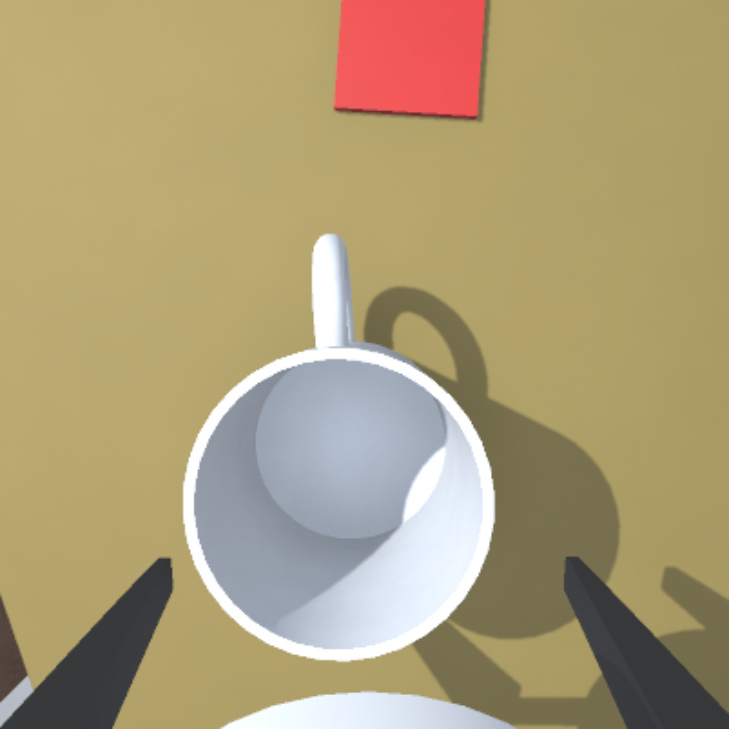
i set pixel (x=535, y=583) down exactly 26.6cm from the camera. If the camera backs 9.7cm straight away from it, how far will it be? 36.3cm
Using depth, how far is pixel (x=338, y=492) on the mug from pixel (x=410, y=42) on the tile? Approx. 18.6cm
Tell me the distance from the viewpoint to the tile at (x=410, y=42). Approx. 25cm
